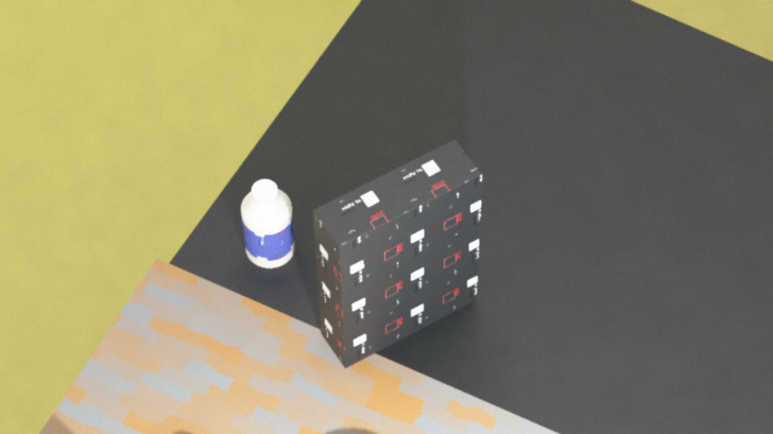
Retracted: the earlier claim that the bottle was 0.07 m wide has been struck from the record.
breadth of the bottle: 0.06 m
